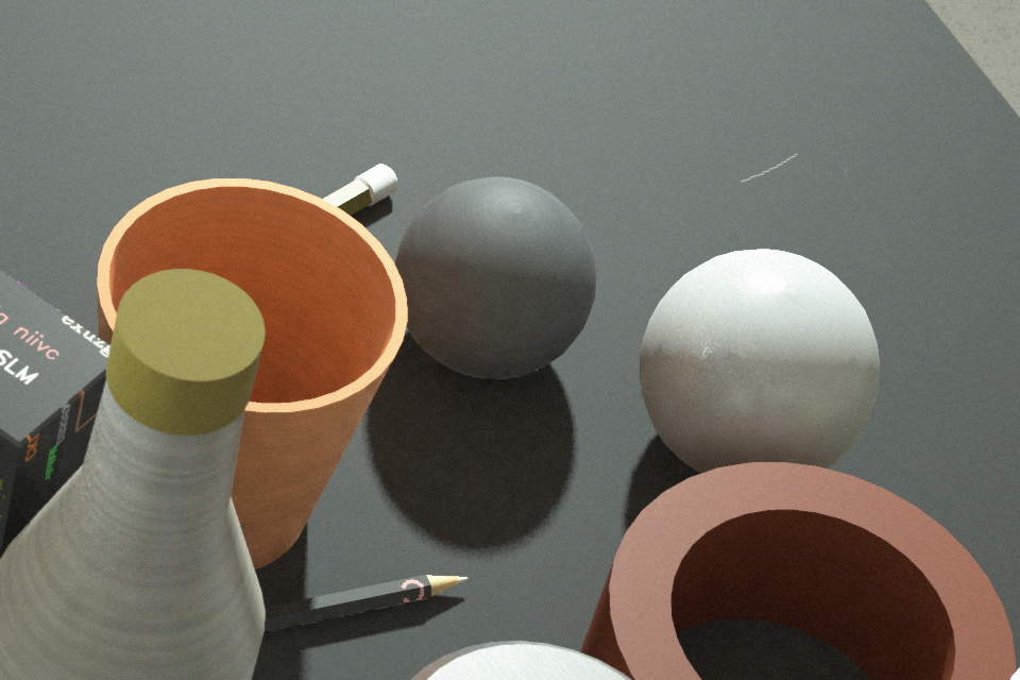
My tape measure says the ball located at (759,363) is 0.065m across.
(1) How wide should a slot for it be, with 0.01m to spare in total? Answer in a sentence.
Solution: It works out to 0.075m.
